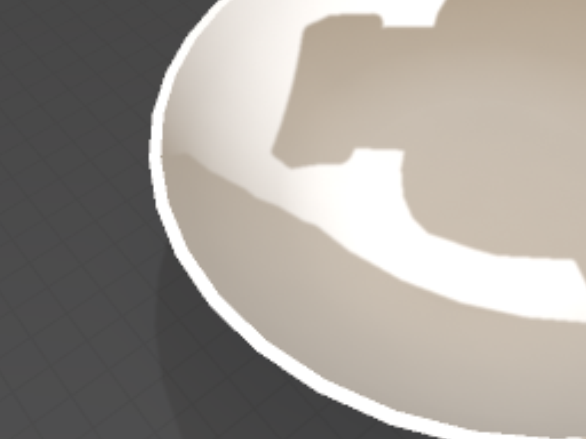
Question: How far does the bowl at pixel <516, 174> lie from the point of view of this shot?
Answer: About 25.6 cm

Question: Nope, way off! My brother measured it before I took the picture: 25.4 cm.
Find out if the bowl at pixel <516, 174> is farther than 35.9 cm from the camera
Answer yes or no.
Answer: No

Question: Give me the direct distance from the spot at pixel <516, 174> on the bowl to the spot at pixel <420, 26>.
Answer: About 6.1 cm

